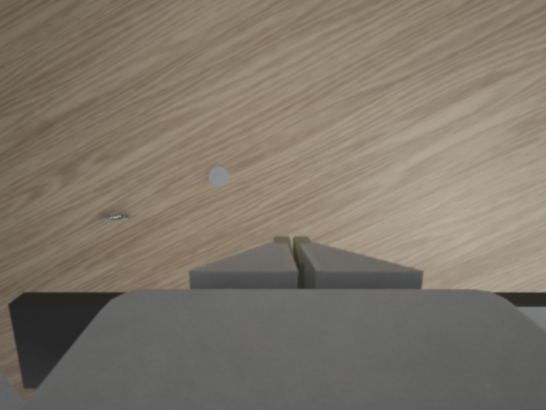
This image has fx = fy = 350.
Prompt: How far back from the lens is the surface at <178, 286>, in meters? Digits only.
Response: 0.401

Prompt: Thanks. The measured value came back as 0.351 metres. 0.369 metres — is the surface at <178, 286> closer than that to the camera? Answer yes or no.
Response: yes

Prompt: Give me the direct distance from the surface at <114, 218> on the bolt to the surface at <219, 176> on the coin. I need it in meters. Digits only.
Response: 0.106

